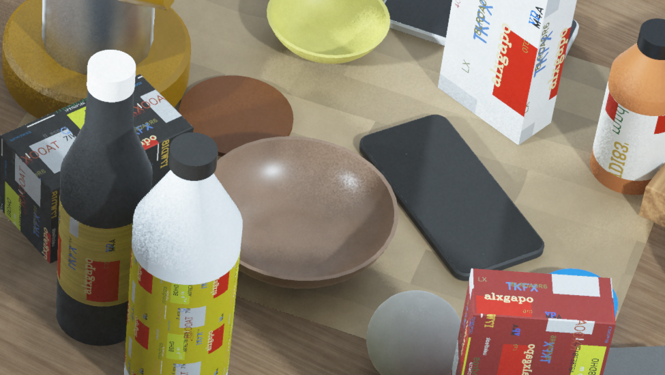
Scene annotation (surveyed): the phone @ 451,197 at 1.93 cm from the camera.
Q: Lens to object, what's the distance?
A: 1.93 cm can't be right. It looks like about 1.93 m.
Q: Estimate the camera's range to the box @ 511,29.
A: 1.93 m
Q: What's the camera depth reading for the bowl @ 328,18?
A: 2.06 m
